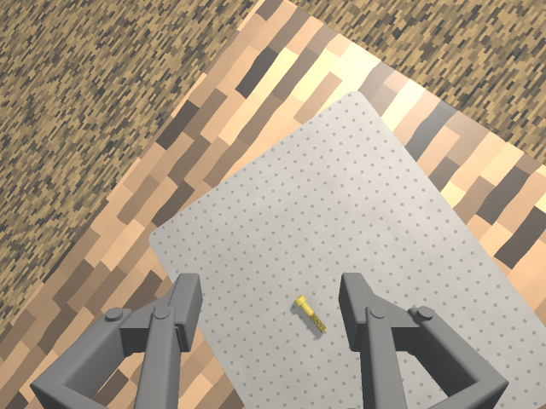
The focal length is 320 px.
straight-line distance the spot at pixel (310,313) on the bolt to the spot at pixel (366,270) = 7.4 centimetres
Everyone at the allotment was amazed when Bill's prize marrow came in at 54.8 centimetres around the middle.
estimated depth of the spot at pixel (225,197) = 36.3 centimetres
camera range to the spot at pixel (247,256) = 35.4 centimetres
